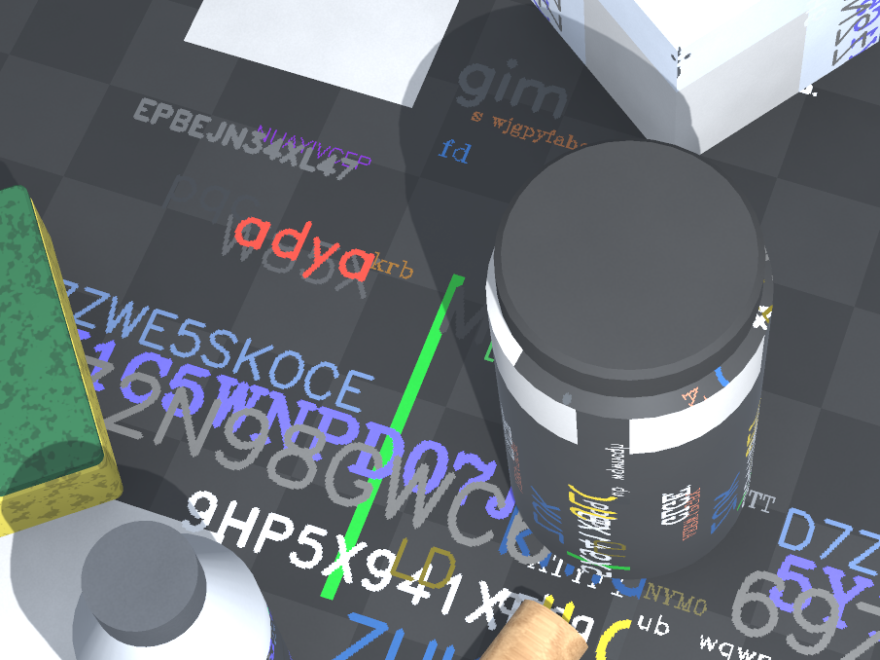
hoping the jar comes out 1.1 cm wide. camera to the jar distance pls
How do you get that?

Physical size ~ 7.6 cm
Edge pixels: (496, 376), (768, 340)
Size in the image = sqrt((768 - 496)**2 + (376 - 340)**2) = 274 px
Focal length ~ 2240 px
Depth = focal length * physical size / size in the image = 2240 * 7.6 / 274 = 62.1 cm
